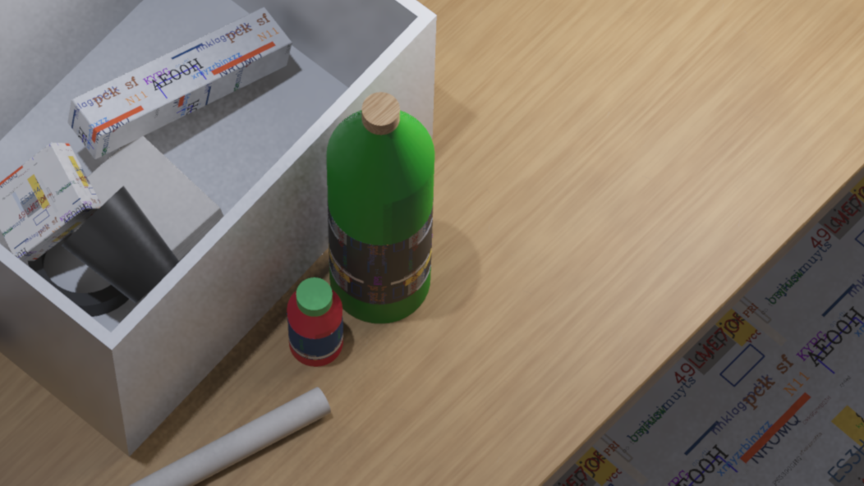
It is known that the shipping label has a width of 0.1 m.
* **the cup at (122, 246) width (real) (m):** 0.08
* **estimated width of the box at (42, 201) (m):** 0.09
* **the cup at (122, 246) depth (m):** 2.9
